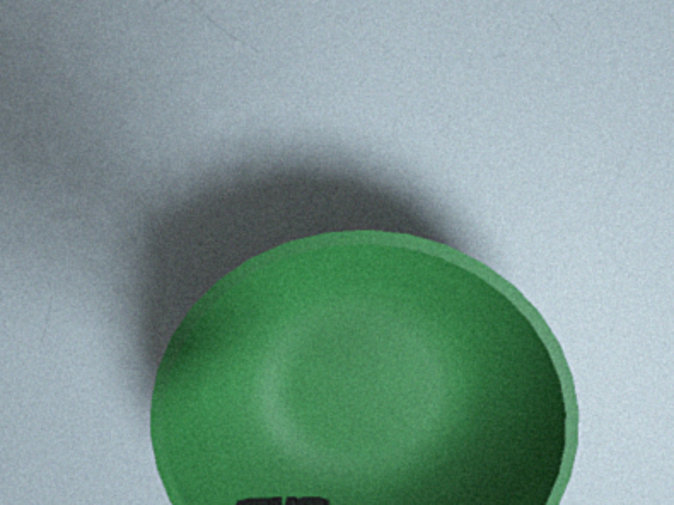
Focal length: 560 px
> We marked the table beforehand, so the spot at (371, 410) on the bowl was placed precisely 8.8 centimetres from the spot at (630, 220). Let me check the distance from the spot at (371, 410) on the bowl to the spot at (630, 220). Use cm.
8.8 centimetres
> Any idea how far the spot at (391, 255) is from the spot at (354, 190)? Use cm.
2.7 centimetres
